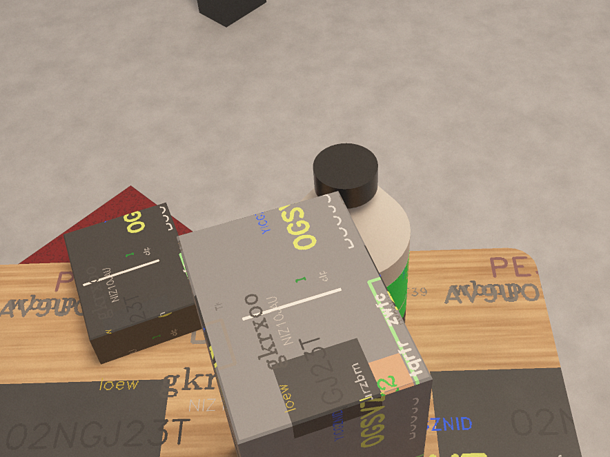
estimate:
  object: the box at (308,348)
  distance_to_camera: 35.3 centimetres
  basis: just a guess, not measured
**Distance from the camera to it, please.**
Roughly 26.7 centimetres from the viewpoint.

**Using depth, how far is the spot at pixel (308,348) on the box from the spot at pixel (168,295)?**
The distance is about 22.3 centimetres.

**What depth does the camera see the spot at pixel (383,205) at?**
Approximately 38 centimetres.

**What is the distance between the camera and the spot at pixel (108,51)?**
Close to 189.6 centimetres.

